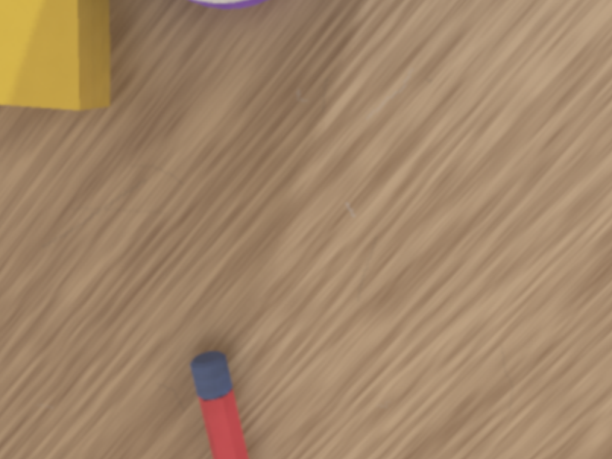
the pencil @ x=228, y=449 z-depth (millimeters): 199
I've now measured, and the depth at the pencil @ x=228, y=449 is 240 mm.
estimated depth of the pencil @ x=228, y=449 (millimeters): 240
